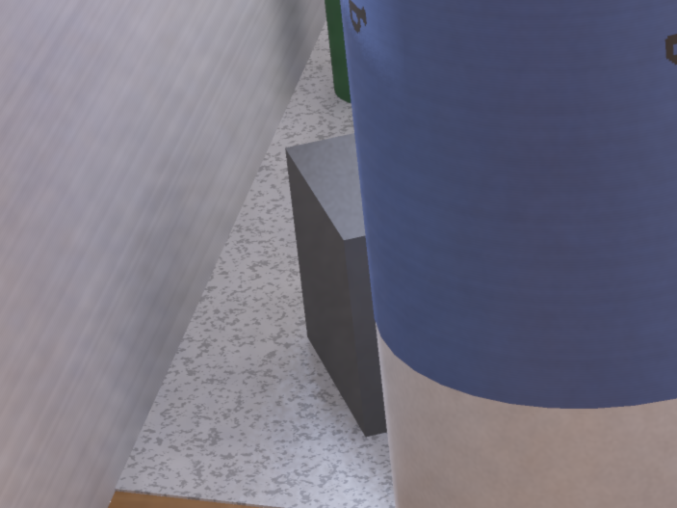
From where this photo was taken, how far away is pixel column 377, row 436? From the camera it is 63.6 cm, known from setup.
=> 63.6 cm.
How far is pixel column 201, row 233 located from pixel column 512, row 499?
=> Roughly 15.5 cm.
